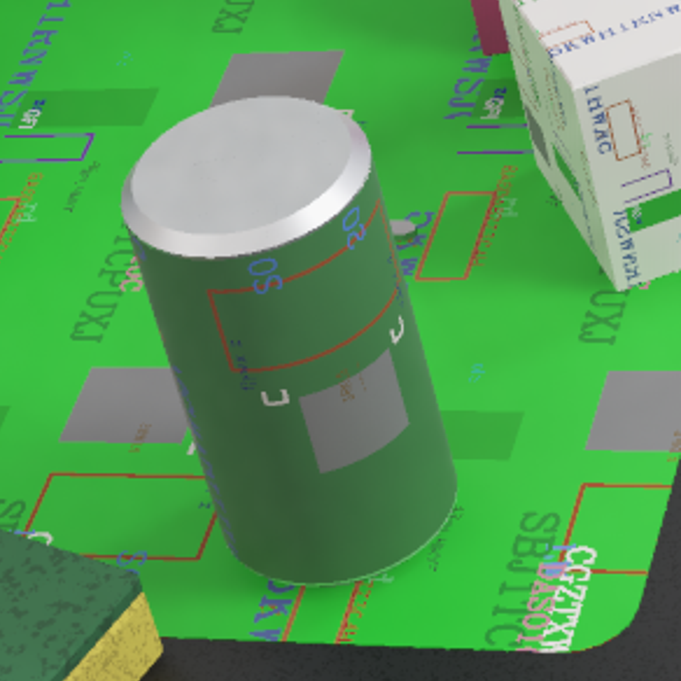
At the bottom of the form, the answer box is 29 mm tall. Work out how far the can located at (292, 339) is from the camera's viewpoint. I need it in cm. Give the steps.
True span ≈ 6.4 cm
Edges: (176, 378), (411, 305)
Apparent span = √((411 - 176)² + (378 - 305)²) = 246 px
Focal length ≈ 3790 px
Distance = focal length · true span / apparent span = 3790 · 6.4 / 246 = 98.6 cm
